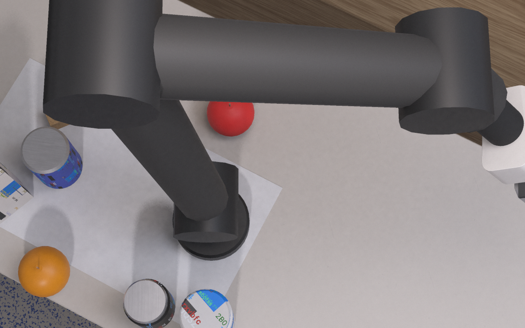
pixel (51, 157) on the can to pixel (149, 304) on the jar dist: 0.27 m
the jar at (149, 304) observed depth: 1.3 m
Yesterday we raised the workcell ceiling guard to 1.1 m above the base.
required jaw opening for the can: 0.07 m
